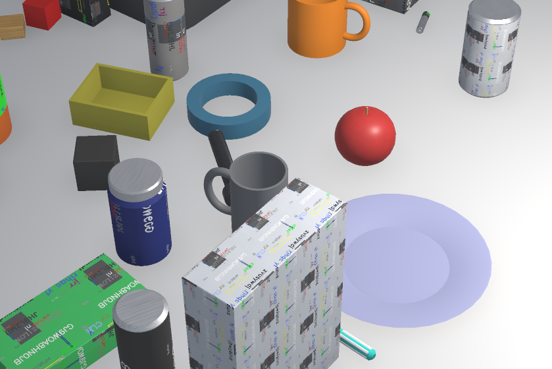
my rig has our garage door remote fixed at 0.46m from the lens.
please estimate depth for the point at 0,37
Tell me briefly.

It's about 1.56m away.

